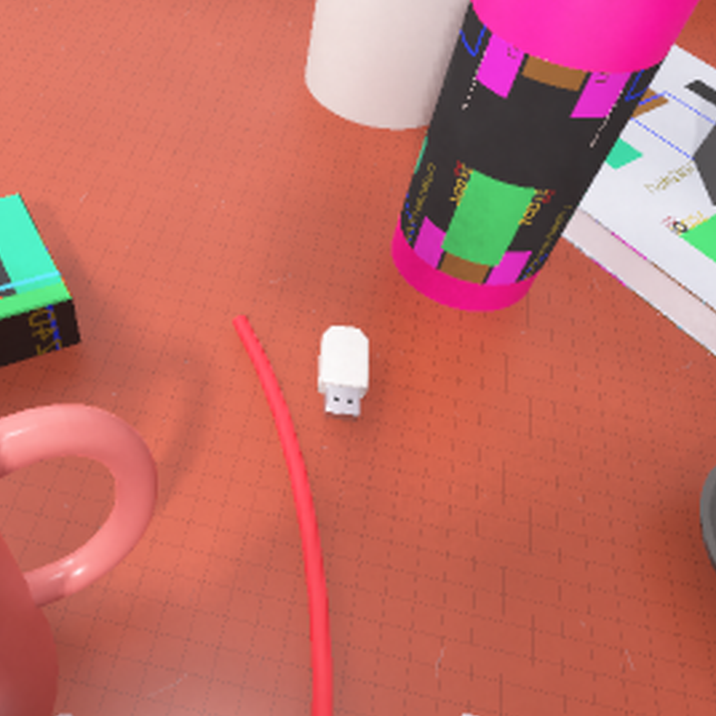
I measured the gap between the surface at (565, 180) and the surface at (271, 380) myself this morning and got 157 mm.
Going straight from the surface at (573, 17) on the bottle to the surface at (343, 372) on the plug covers 160 mm.
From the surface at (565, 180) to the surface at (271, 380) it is 157 mm.
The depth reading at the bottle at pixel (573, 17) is 280 mm.
